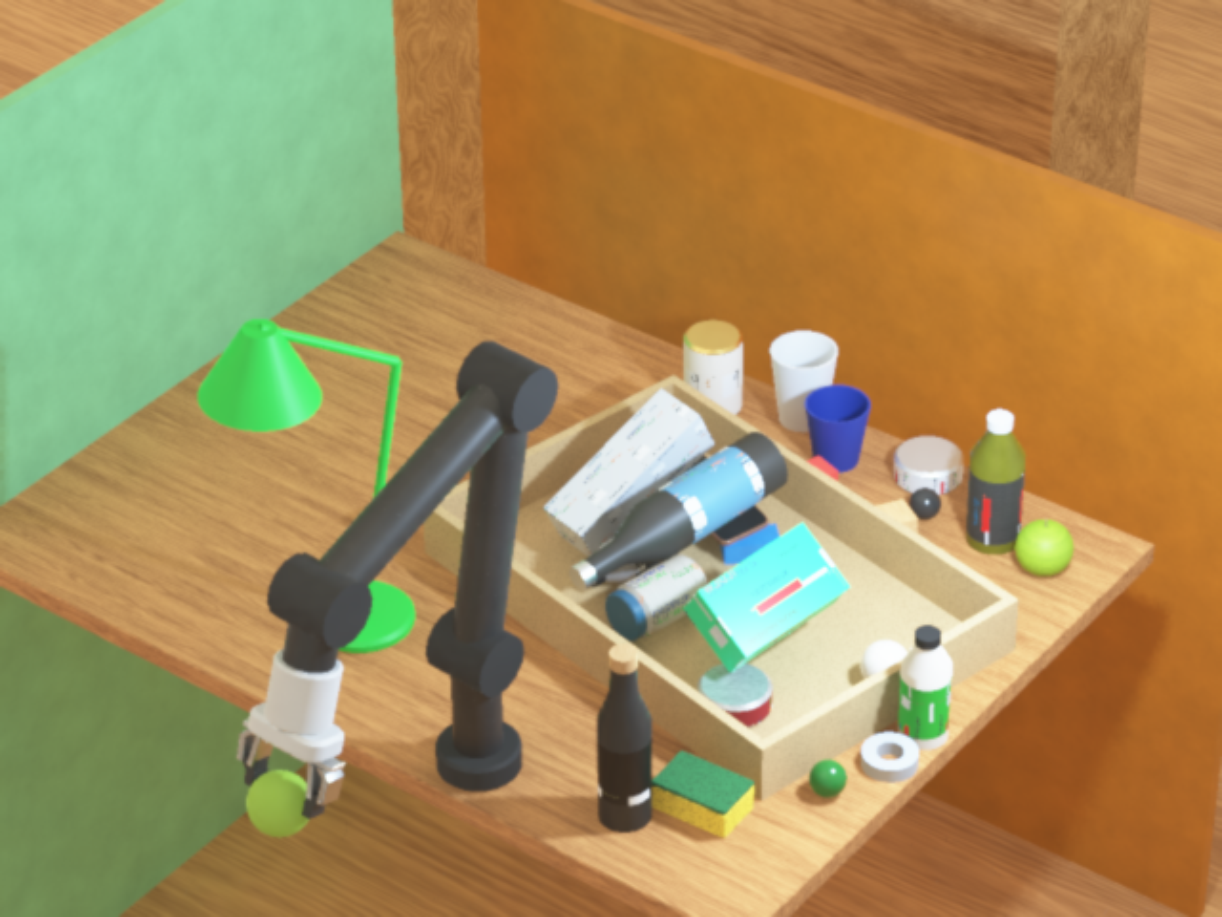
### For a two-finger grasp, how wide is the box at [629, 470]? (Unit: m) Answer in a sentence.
That'd be about 0.08 meters.

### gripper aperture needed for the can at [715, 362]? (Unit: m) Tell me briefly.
Probably around 0.07 meters.

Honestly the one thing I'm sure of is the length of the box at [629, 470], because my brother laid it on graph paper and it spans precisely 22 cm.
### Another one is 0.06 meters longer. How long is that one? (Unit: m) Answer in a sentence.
It works out to 0.28 meters.

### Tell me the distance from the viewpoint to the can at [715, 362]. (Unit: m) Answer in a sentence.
That's 4.87 meters.

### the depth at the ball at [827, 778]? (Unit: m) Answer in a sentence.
That's 4.32 meters.

